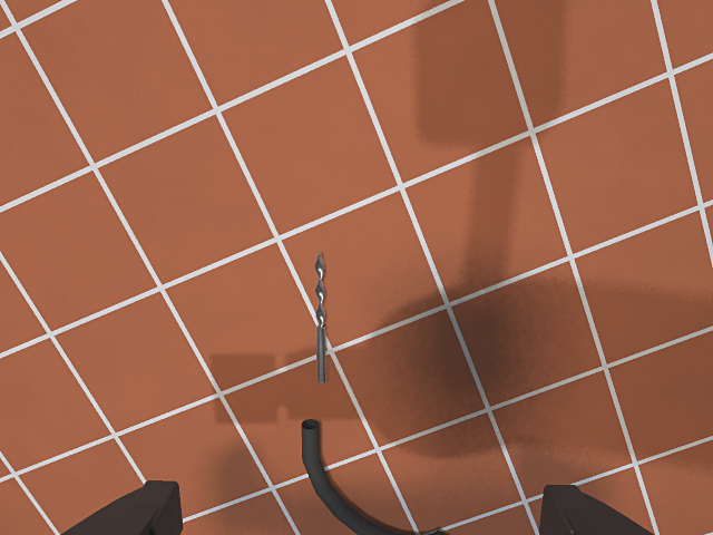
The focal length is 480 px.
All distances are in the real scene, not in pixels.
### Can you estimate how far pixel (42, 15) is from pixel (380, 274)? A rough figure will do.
14 centimeters

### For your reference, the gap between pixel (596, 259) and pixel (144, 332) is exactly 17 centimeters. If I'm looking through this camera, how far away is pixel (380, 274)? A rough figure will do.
17 centimeters

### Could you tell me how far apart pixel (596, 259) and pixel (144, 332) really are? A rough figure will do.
17 centimeters

